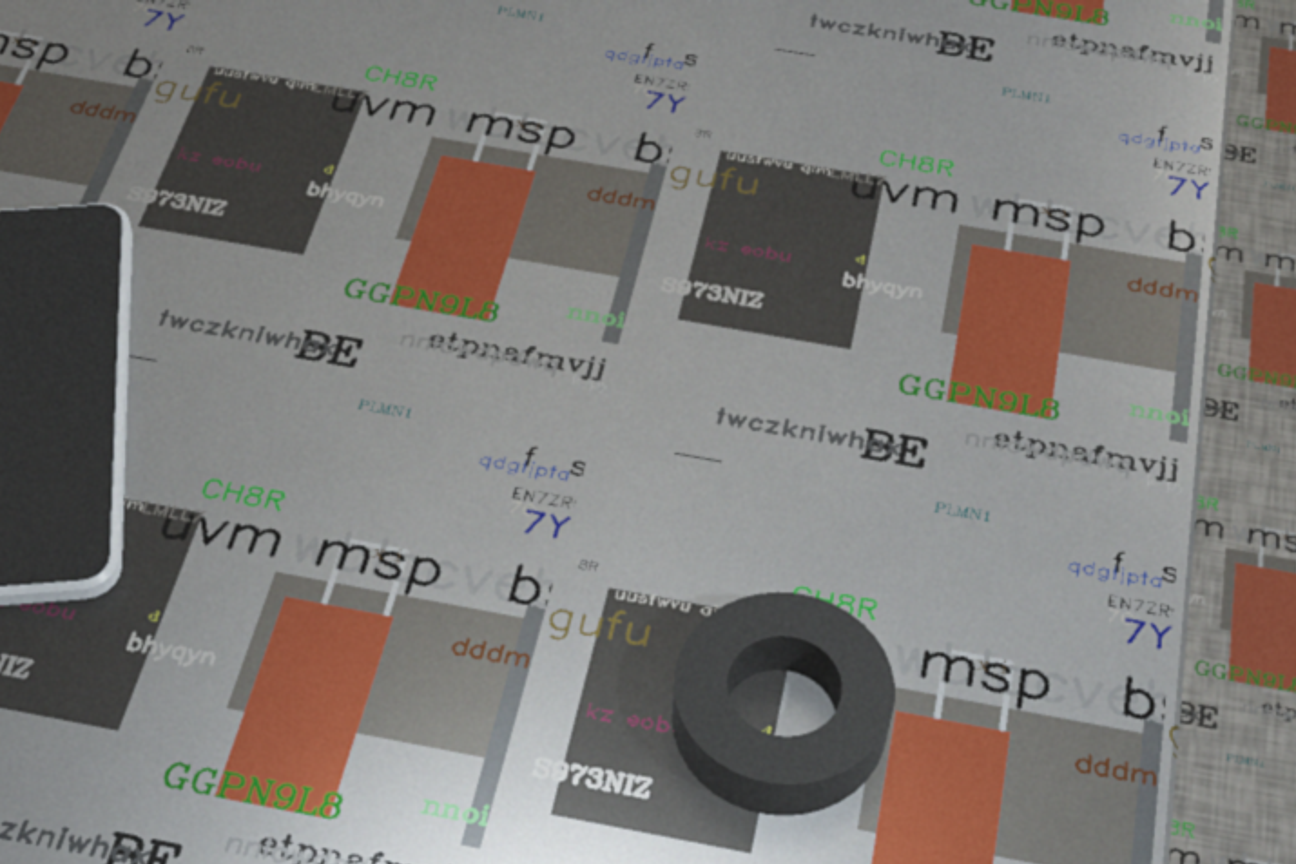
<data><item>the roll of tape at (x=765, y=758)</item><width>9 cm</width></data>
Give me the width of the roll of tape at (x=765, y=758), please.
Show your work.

Actual span = 9.0 cm (your figure)
There's nothing to calculate: the width is 9.0 cm.
